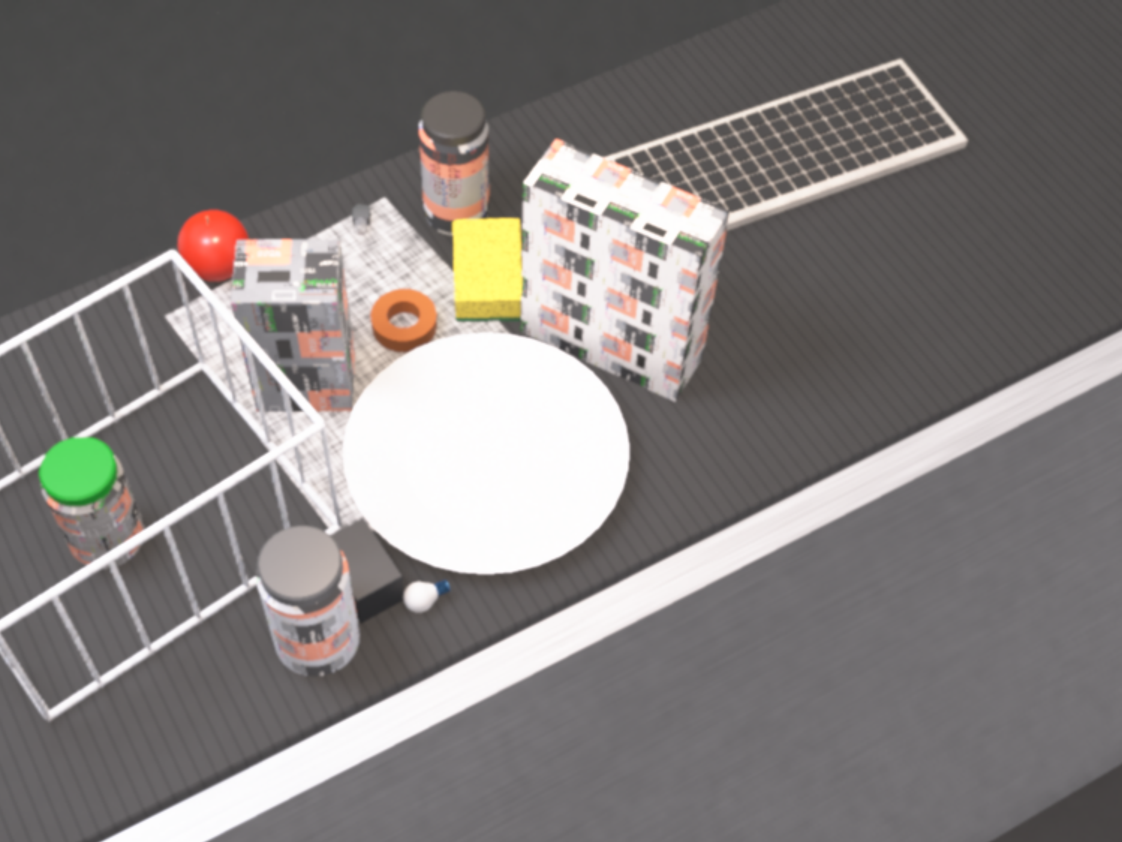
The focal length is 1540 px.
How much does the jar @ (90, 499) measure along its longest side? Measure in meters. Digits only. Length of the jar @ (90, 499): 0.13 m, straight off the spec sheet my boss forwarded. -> 0.13
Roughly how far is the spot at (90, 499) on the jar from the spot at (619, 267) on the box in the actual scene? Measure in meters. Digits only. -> 0.61
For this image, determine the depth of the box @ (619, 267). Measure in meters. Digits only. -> 1.66
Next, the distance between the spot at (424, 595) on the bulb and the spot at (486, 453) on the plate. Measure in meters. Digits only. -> 0.21
